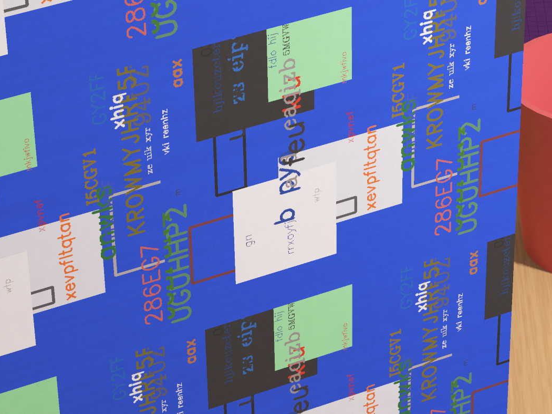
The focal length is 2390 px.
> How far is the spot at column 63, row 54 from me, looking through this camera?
27.2 inches.
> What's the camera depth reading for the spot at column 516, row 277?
42 inches.
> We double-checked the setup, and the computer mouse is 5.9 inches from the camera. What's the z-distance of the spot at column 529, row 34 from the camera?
113 inches.
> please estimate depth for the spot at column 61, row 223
28.4 inches.
